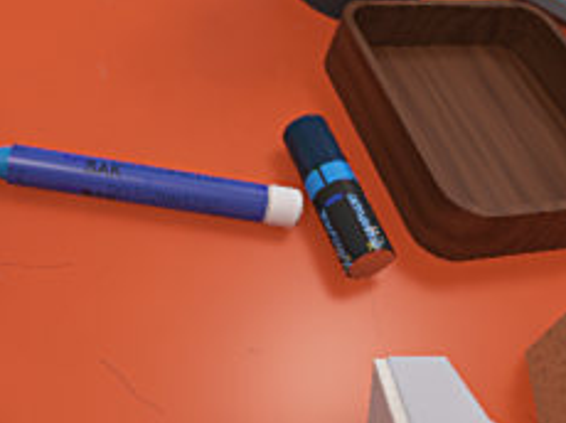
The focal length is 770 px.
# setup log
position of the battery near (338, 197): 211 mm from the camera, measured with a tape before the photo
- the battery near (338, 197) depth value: 211 mm
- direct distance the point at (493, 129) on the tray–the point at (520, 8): 53 mm
